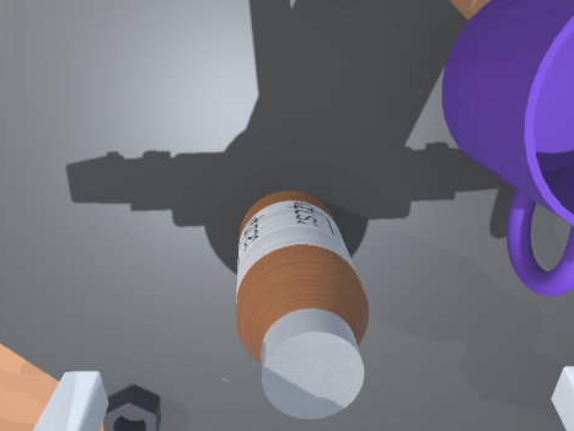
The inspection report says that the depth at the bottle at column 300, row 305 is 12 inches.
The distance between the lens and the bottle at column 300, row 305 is 12 inches.
